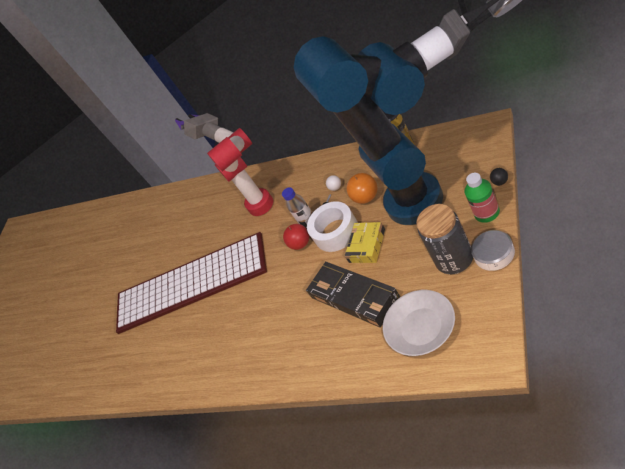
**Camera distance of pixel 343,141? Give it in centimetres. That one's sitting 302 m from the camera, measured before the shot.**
302 m can't be right. It looks like about 302 cm.

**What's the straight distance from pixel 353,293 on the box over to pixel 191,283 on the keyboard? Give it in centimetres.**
48 cm.

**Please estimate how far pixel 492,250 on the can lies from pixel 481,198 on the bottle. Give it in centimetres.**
11 cm.

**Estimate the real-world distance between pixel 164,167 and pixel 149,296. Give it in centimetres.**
86 cm.

